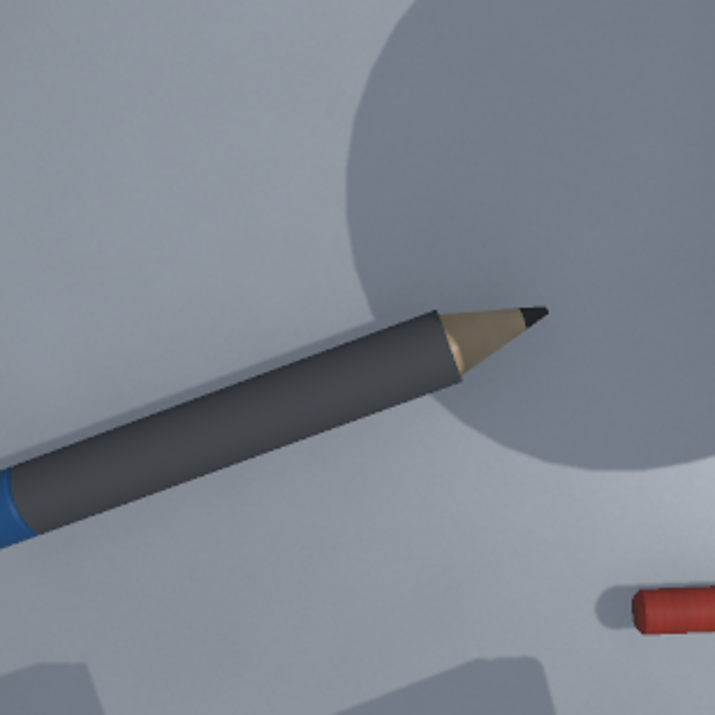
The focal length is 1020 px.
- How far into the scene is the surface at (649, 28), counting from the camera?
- 15.2 cm
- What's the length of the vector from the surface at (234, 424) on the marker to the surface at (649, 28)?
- 8.4 cm
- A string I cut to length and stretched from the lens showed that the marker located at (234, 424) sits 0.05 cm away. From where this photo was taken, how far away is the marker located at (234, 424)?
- About 14.8 cm, going by the photo. Is 0.05 cm a typo?
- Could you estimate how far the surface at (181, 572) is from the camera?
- 16.2 cm
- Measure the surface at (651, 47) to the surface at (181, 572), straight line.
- 10.7 cm
